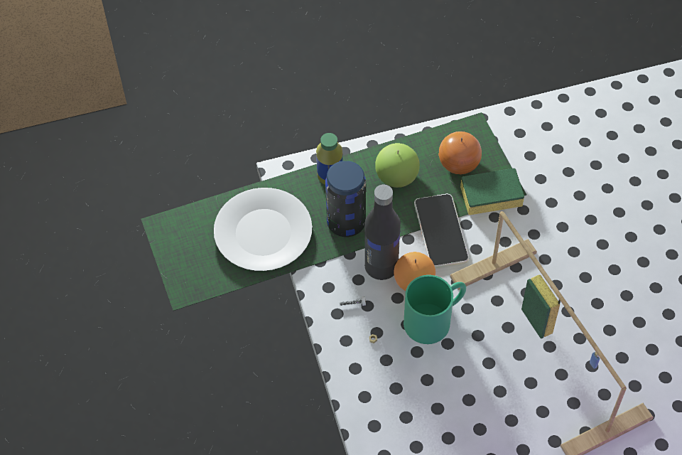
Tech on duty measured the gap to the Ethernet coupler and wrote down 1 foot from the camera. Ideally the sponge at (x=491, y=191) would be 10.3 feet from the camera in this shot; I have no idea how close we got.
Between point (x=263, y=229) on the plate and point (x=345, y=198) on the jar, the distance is 0.6 feet.
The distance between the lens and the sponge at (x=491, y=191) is 7.7 feet.
